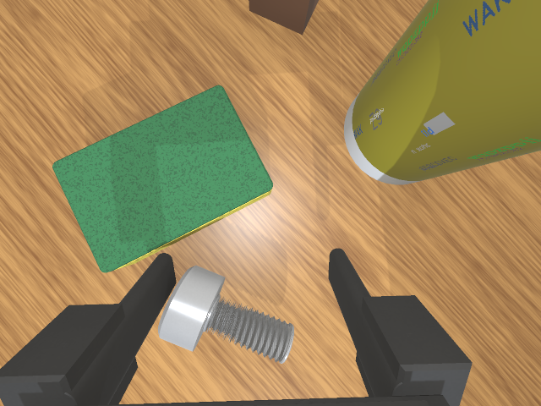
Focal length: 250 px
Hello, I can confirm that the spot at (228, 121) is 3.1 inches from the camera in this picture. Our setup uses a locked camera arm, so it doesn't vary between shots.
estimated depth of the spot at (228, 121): 3.1 inches
